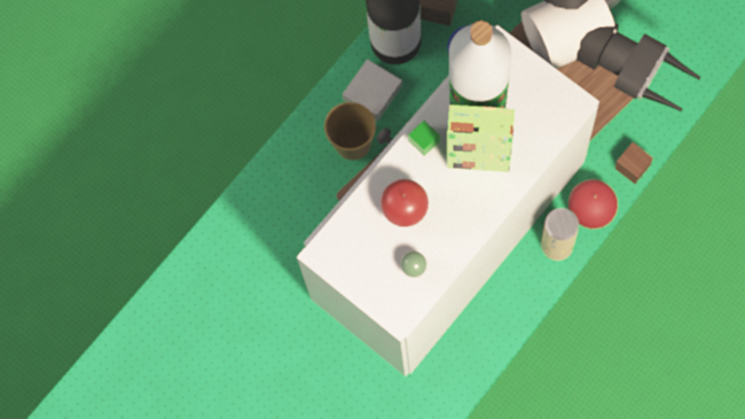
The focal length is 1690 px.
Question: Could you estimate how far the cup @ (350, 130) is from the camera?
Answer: around 2.87 m

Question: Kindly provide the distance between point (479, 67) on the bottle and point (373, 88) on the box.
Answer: around 0.56 m

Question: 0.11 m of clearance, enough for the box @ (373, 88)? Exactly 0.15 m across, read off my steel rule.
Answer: no

